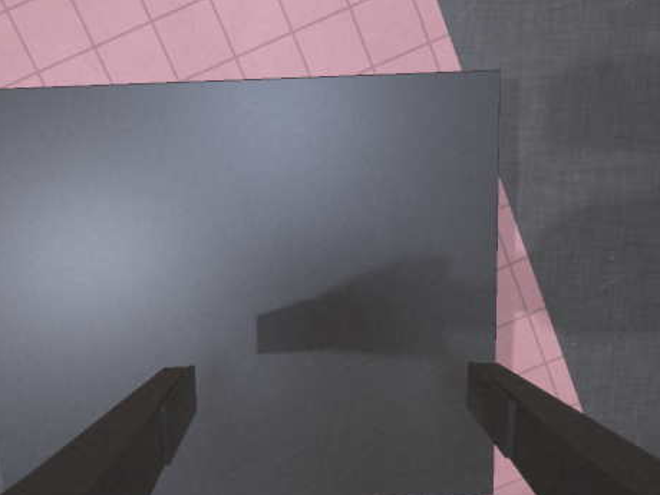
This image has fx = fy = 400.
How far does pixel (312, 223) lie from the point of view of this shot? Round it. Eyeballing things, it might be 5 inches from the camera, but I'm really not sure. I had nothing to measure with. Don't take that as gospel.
Looks like 7 inches.
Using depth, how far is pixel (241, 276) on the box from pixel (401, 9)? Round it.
Roughly 6 inches in a straight line.
